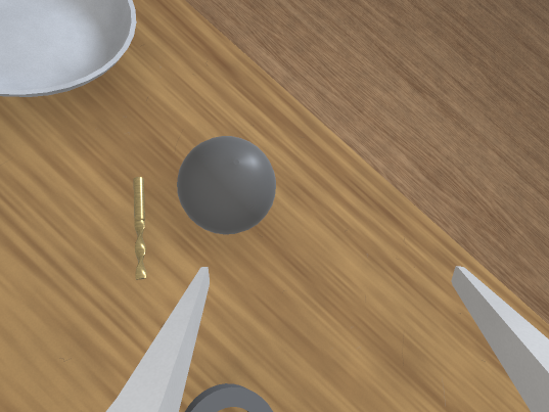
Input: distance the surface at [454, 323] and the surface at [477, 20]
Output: 2352 millimeters
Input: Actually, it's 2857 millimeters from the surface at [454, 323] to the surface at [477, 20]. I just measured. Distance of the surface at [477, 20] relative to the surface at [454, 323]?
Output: 2857 millimeters
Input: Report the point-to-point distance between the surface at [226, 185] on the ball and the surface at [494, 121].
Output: 2323 millimeters
